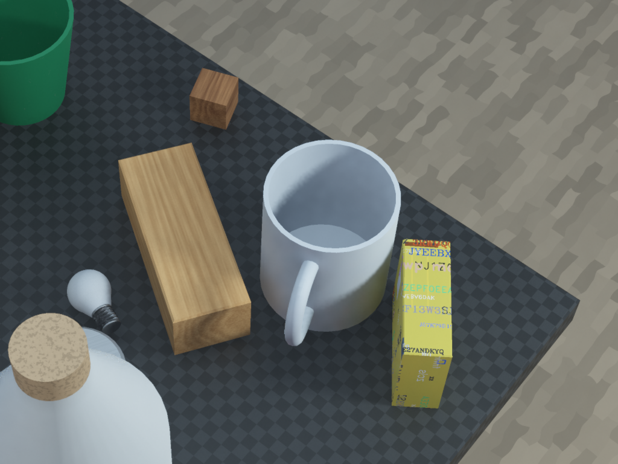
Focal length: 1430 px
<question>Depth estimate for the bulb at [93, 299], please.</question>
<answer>The camera is 89.5 cm from the bulb at [93, 299].</answer>
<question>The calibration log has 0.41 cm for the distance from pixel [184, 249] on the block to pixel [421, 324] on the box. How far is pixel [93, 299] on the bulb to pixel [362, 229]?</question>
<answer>Just about 18.2 cm.</answer>
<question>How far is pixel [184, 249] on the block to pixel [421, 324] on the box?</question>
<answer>0.41 cm can't be right. It looks like about 15.9 cm.</answer>
